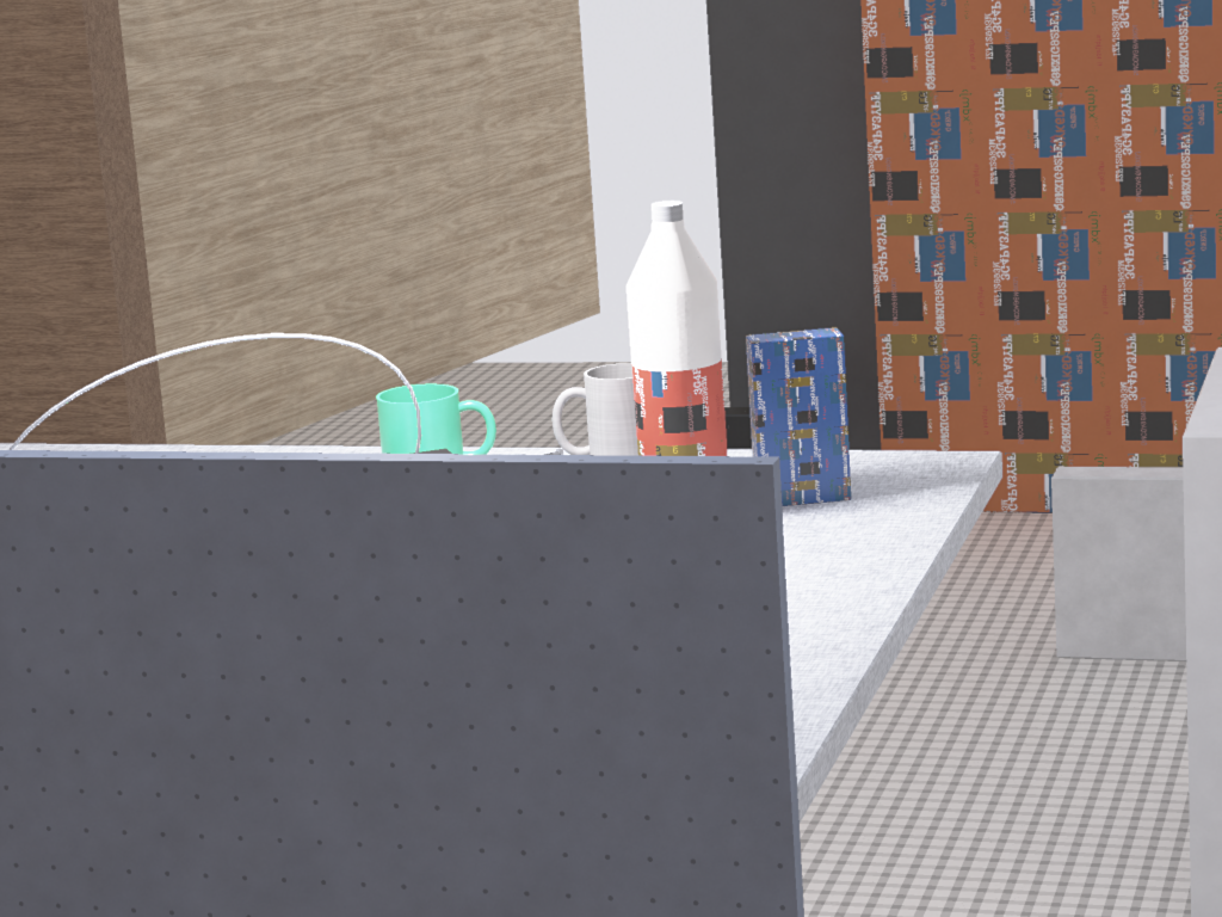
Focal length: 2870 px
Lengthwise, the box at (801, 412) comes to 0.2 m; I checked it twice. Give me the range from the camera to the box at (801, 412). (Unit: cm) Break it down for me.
Physical size = 20.0 cm (as stated)
Edge pixels: (794, 331), (804, 504)
Size in the image = √((804 - 794)² + (504 - 331)²) = 173 px
Distance = focal length · physical size / size in the image = 2870 · 20.0 / 173 = 331.8 cm
